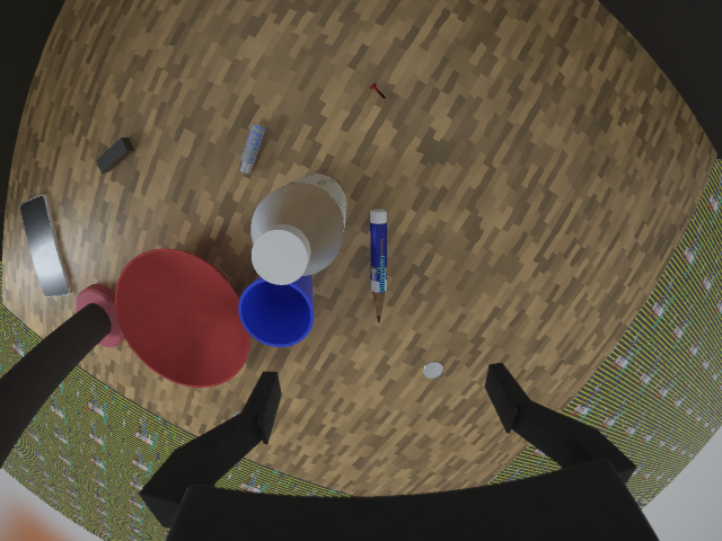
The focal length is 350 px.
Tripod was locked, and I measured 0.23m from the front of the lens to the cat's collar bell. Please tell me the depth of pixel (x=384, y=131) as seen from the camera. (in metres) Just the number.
0.324

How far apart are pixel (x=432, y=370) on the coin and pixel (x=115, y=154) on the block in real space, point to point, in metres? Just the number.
0.46

